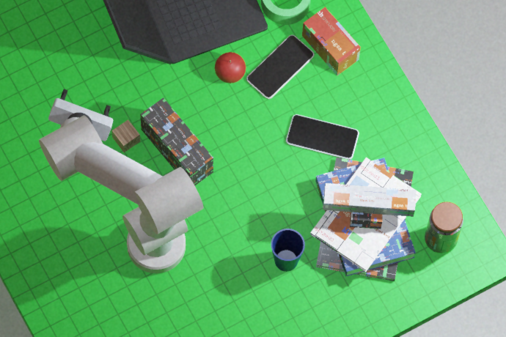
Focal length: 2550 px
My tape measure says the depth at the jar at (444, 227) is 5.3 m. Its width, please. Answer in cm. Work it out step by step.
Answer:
Distance ~ 530.0 cm (your figure)
Edge pixels: (427, 223), (460, 231)
Size in pixels = sqrt((460 - 427)**2 + (231 - 223)**2) = 34 px
Physical size = distance * size in pixels / focal length = 530.0 * 34 / 2550 = 7.1 cm
